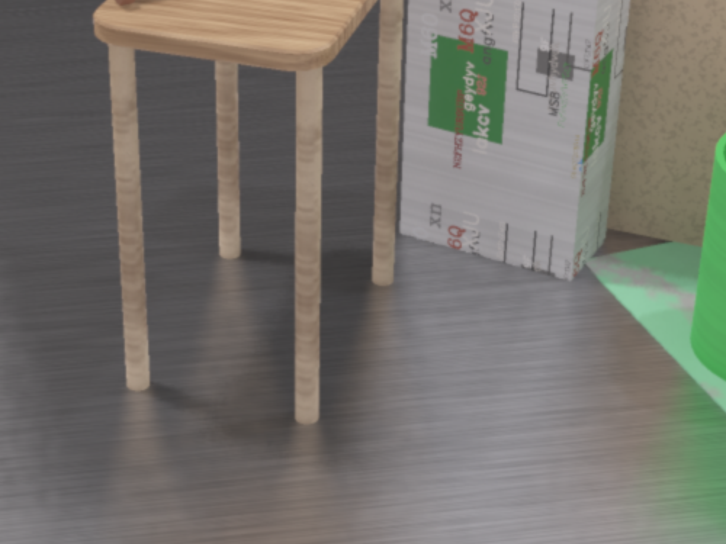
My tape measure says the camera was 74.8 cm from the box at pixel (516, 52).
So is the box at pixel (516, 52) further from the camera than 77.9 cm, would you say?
no
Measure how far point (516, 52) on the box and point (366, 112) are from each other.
18 cm
